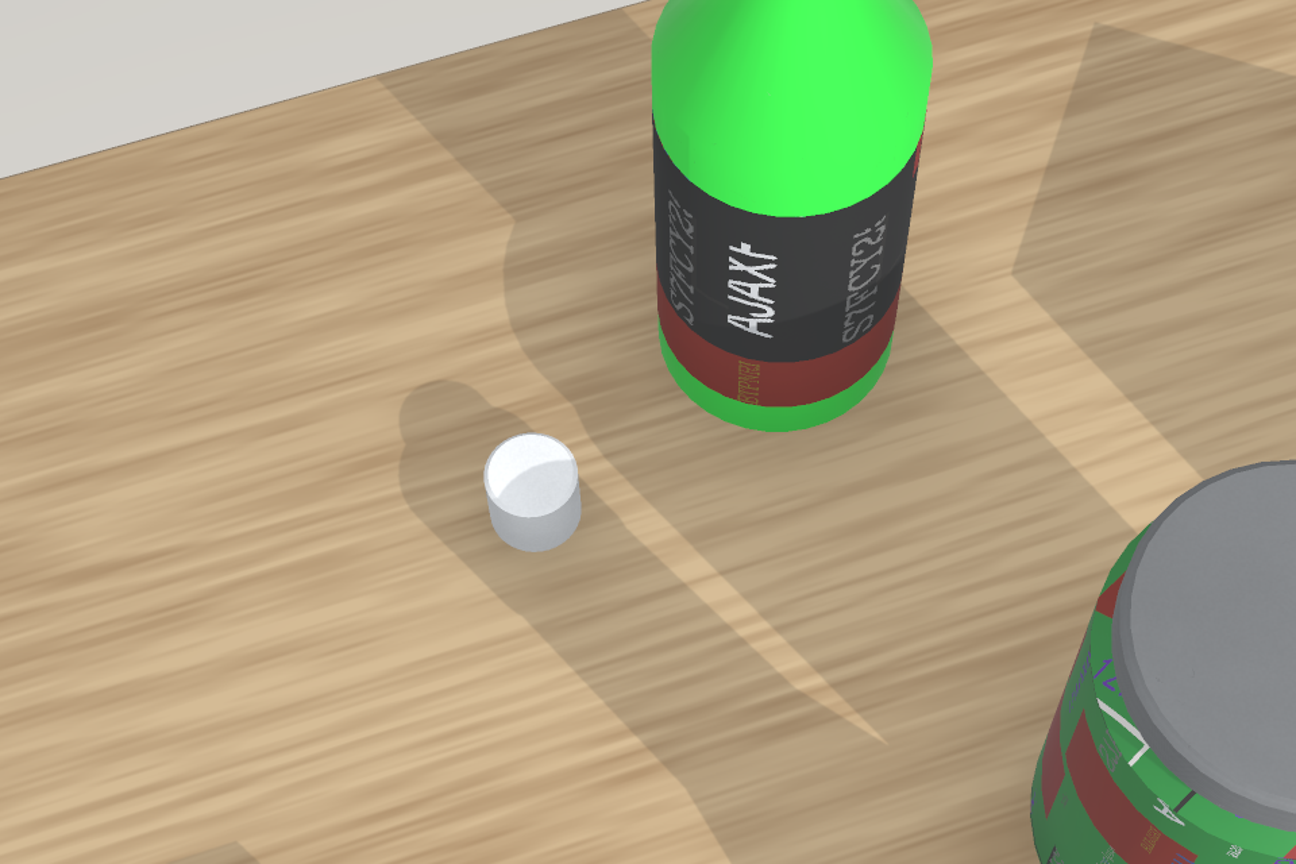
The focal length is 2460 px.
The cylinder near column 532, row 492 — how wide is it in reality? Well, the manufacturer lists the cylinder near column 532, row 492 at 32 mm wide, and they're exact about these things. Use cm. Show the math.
Physical size = 3.2 cm (your figure)
So the width is 3.2 cm.
